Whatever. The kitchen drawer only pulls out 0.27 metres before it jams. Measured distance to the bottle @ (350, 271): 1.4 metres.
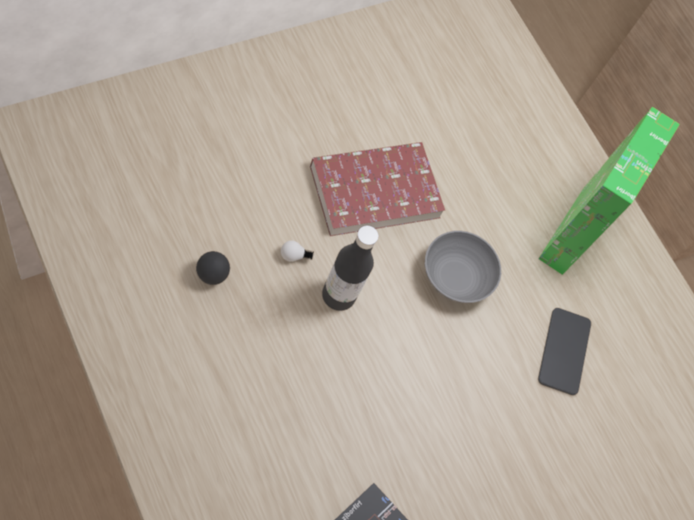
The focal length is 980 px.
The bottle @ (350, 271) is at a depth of 1.4 metres.
